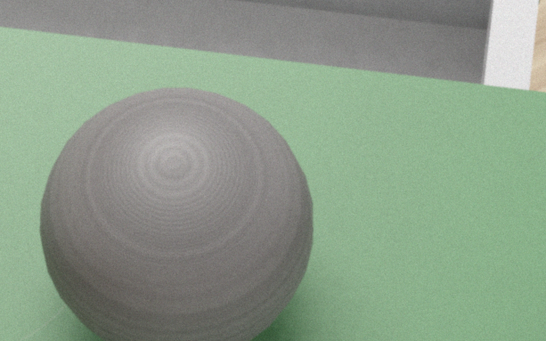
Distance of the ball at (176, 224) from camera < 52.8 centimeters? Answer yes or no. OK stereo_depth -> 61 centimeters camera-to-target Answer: No.
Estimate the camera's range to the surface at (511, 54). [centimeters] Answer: 73.1 centimeters.
